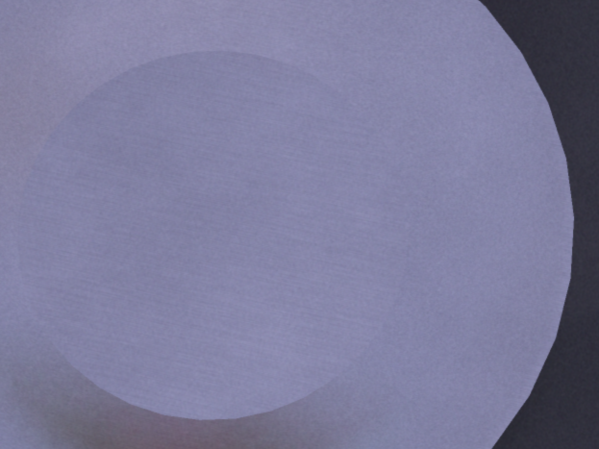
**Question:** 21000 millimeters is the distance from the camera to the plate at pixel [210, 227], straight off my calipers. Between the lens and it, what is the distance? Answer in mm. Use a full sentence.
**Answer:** About 349 millimeters, going by the photo. Is 21000 millimeters a typo?

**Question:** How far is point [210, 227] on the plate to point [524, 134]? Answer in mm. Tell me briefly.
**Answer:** About 94 millimeters.

